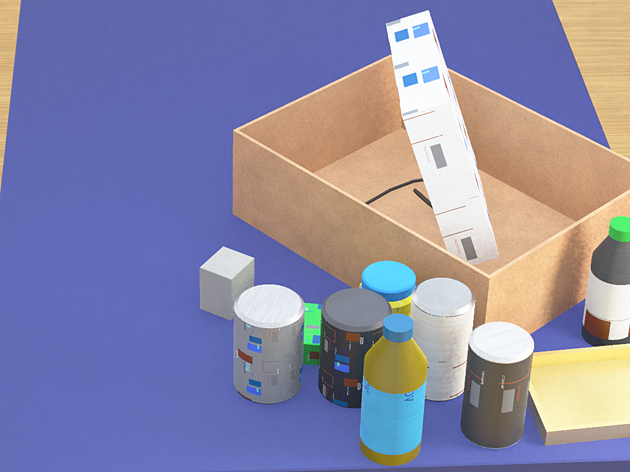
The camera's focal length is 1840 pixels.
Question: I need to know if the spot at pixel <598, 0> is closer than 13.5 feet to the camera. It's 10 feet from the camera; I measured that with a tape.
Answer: yes

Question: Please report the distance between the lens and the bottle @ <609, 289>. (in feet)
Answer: 4.9

